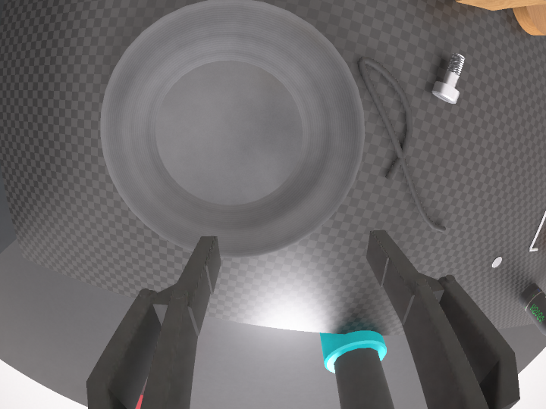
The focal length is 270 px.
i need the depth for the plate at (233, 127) 20.6 cm
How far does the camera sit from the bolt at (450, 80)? 17.2 cm
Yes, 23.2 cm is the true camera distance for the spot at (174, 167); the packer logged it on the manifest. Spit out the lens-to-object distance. 23.2 cm
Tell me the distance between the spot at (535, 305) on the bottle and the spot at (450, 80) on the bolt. 43.1 cm
